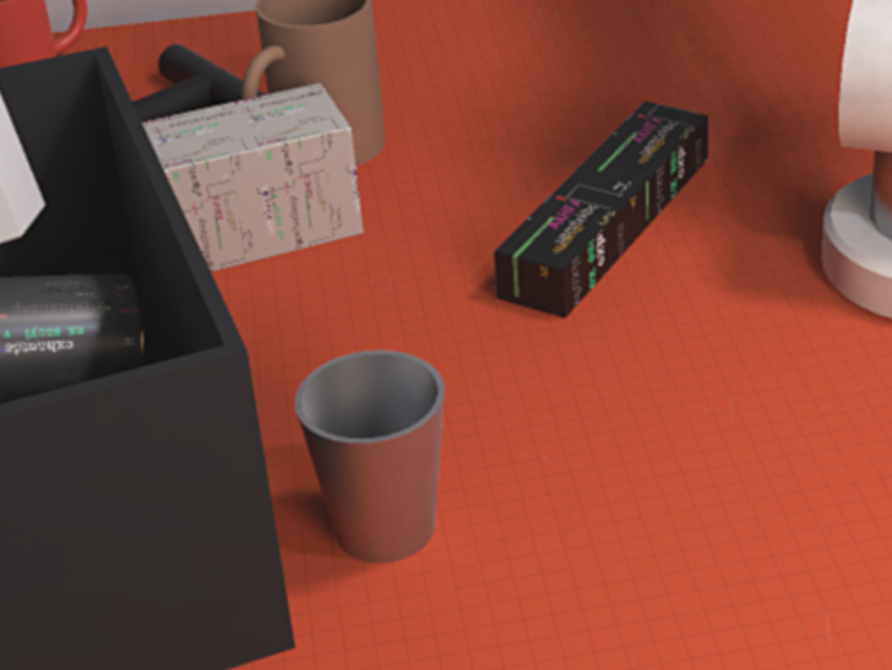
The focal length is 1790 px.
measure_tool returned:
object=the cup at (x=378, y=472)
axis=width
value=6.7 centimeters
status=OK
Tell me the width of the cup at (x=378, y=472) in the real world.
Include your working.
Real size = 6.7 cm (as stated)
There's nothing to calculate: the width is 6.7 cm.
